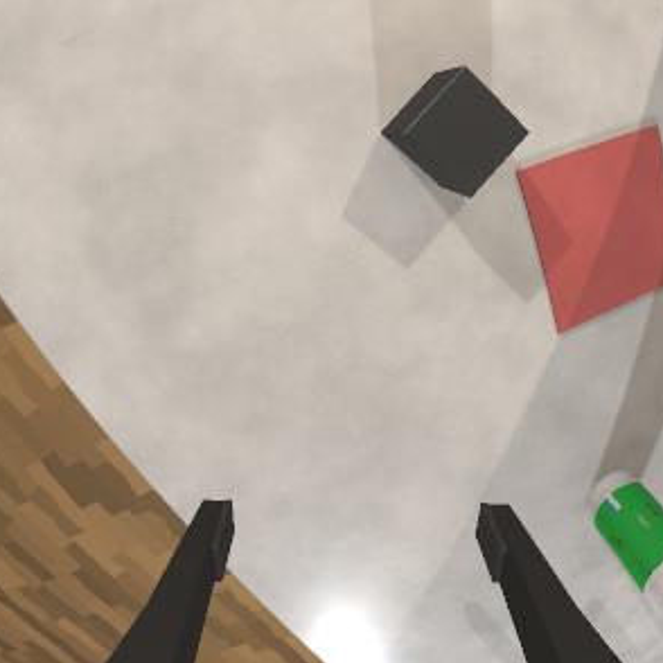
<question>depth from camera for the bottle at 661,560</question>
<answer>258 millimetres.</answer>
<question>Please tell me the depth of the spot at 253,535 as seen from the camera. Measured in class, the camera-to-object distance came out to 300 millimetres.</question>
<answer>300 millimetres.</answer>
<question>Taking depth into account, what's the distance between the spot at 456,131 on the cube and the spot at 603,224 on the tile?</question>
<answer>111 millimetres.</answer>
